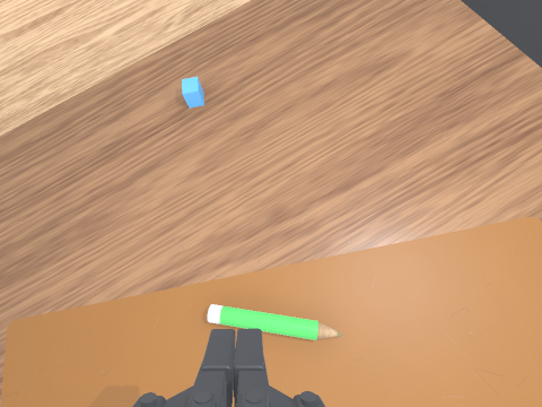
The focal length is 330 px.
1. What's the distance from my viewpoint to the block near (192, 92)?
Roughly 42 cm from the viewpoint.
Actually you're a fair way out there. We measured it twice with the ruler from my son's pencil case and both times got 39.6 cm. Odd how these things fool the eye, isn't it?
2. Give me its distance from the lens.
39.6 cm.
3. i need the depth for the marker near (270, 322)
That's 31.4 cm.
